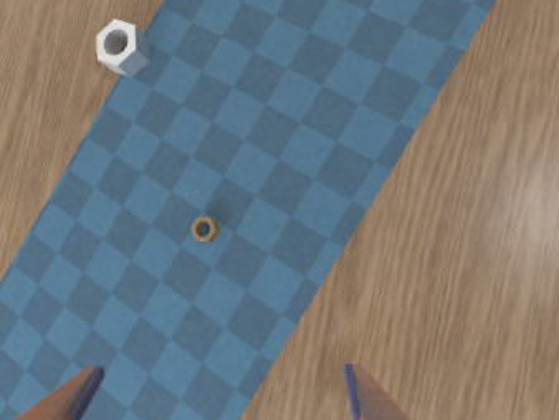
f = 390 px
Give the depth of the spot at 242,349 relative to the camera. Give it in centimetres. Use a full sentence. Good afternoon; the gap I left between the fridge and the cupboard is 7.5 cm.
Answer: The z-distance from the camera to the spot at 242,349 is 25.1 centimetres.
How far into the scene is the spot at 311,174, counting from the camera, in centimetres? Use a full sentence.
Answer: Along the camera's viewing axis, the spot at 311,174 is 26 centimetres out.
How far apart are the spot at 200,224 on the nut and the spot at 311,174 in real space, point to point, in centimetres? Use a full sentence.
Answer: A straight line from the spot at 200,224 on the nut to the spot at 311,174 would be 8.3 centimetres long.
